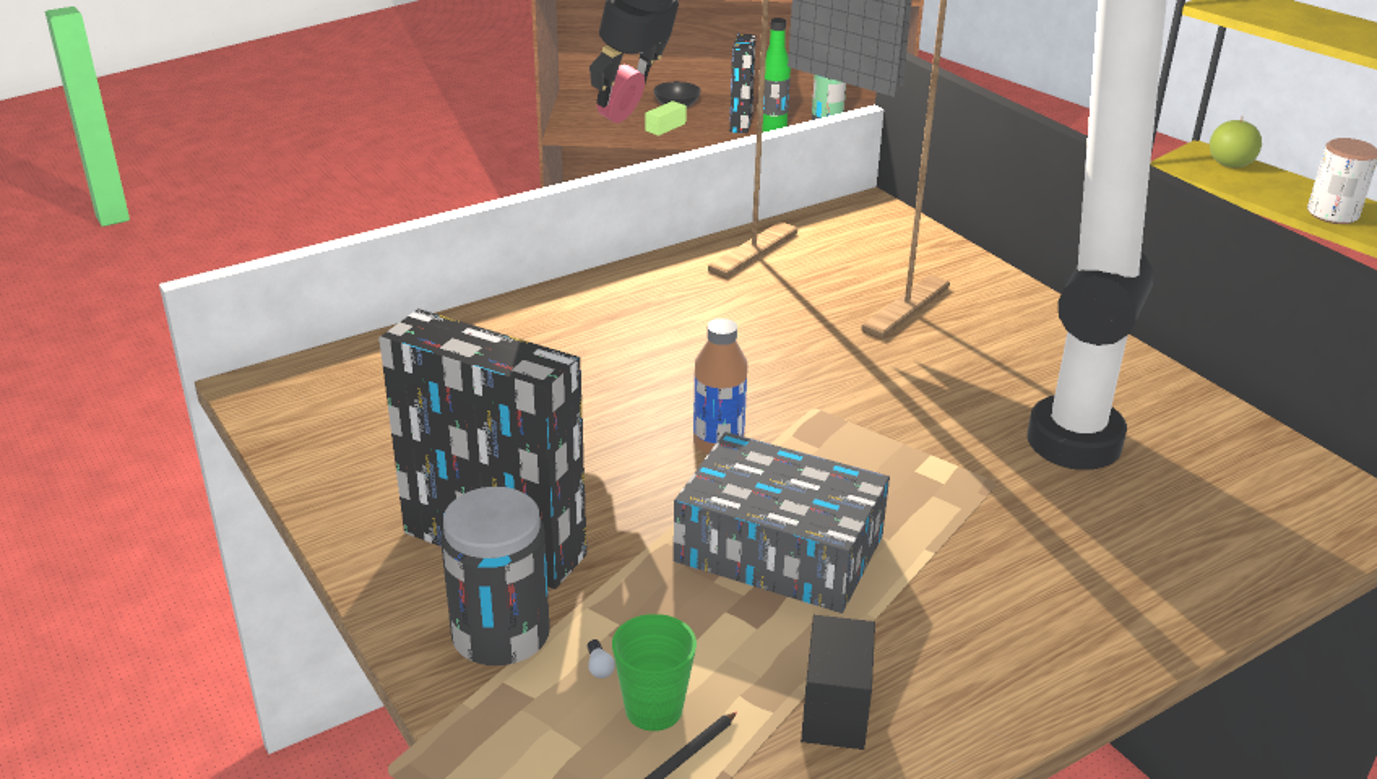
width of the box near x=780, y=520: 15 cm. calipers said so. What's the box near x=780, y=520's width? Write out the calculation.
Real size = 15.0 cm (as stated)
There's nothing to calculate: the width is 15.0 cm.
